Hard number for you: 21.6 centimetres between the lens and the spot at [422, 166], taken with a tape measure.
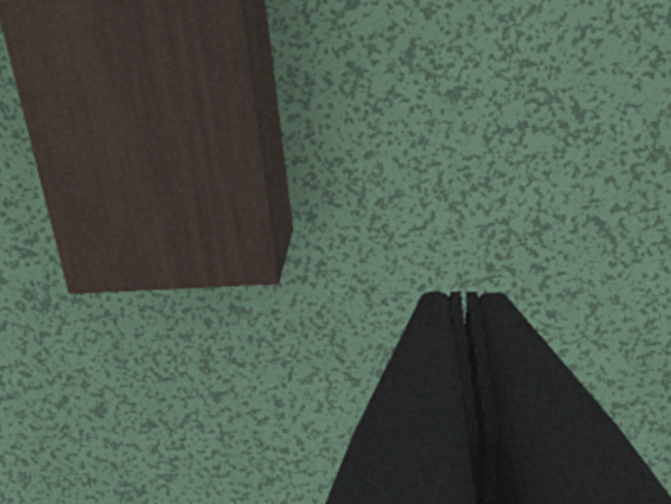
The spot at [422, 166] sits 21.6 centimetres from the camera.
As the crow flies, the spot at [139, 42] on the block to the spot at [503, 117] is 8.8 centimetres.
